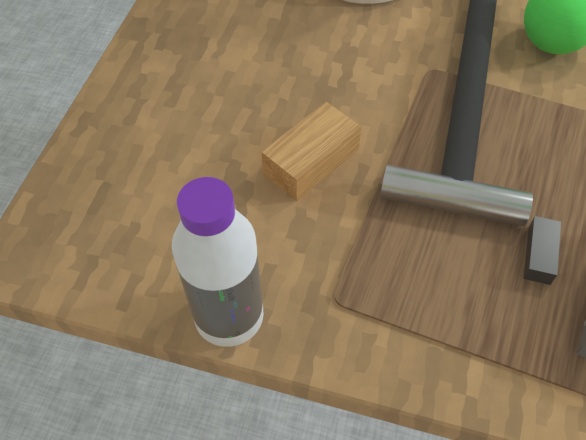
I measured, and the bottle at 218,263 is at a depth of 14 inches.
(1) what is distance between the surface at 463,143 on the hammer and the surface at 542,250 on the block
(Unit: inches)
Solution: 3.9 inches
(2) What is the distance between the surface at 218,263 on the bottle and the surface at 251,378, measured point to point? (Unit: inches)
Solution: 4.7 inches
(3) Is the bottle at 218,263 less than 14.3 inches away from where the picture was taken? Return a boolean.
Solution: true
